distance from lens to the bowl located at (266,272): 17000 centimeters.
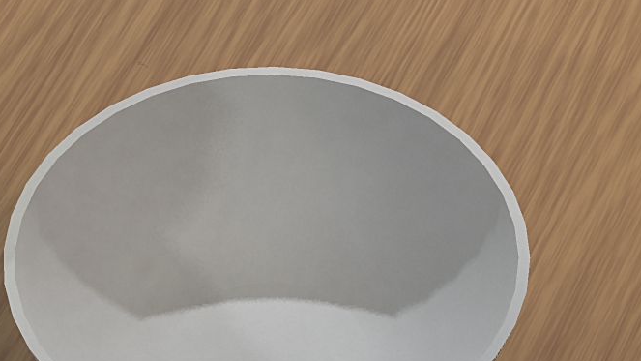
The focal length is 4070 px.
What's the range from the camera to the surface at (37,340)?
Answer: roughly 105.1 centimeters
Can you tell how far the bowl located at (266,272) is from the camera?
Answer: Roughly 112.3 centimeters. The 17000 centimeters figure must have the wrong number or unit.
